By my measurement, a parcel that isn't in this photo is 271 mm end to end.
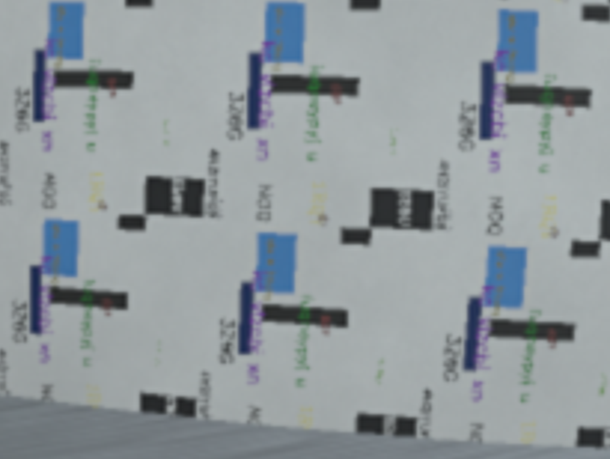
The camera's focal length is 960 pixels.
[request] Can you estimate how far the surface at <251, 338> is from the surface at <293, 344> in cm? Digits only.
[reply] 1.3
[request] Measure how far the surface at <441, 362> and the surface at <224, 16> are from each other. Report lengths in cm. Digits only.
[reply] 12.1
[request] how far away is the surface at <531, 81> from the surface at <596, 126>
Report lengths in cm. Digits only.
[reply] 2.3
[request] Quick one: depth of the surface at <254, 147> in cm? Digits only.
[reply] 28.2
